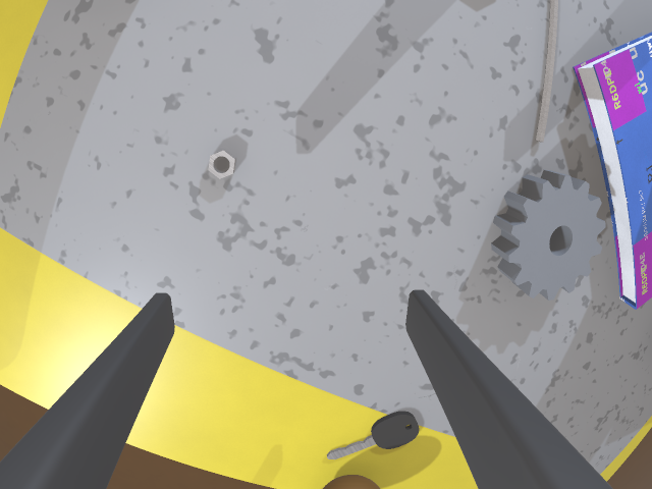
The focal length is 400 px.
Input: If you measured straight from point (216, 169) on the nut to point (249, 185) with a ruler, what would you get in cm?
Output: 1.4 centimeters
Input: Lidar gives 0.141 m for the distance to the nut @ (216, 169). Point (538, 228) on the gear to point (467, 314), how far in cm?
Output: 5.1 centimeters
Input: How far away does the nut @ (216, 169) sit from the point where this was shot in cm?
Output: 14.1 centimeters
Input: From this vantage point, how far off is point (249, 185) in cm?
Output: 14.7 centimeters
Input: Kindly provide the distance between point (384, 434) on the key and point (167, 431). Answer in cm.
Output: 11.4 centimeters
